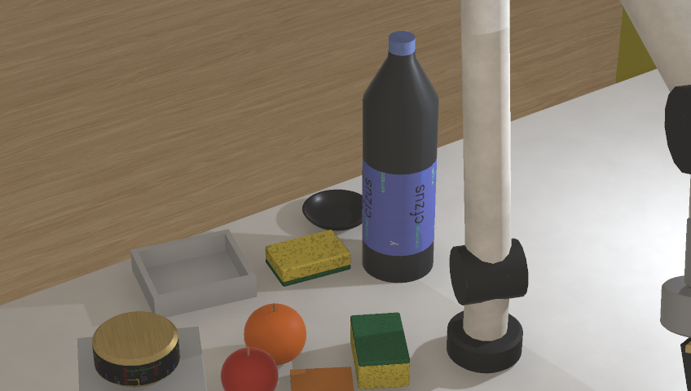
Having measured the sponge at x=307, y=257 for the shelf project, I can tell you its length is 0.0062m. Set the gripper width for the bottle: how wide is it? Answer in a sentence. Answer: That'd be about 0.09m.
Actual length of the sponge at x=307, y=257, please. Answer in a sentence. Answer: About 0.1m, going by the photo. Is 0.0062m a typo?
